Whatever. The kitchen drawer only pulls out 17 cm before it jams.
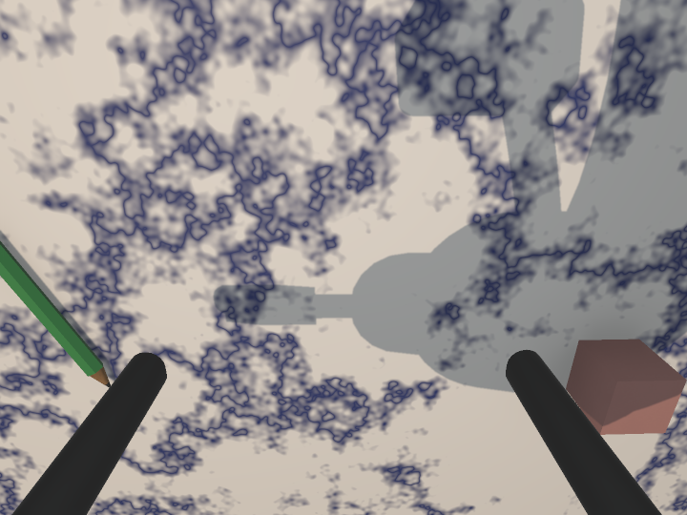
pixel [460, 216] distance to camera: 16.3 cm
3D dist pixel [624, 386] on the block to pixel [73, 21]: 23.2 cm
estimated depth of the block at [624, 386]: 16.4 cm
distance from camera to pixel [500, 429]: 20.8 cm
